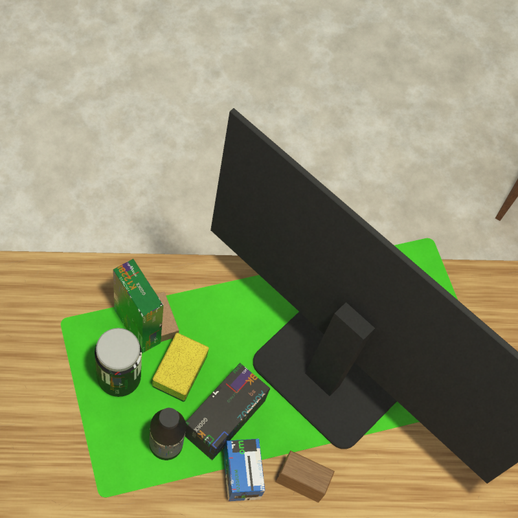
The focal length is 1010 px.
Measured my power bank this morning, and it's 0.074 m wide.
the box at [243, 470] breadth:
0.06 m
